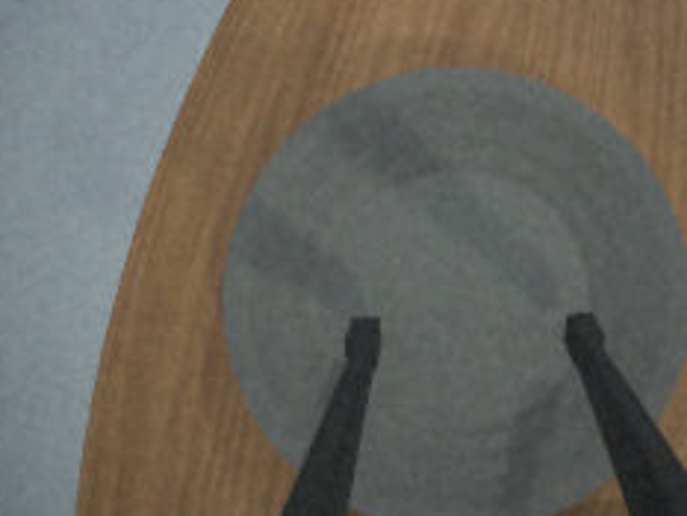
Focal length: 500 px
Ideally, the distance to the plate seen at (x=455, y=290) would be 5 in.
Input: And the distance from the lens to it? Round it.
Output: 7 in
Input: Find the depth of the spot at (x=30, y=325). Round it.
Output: 49 in
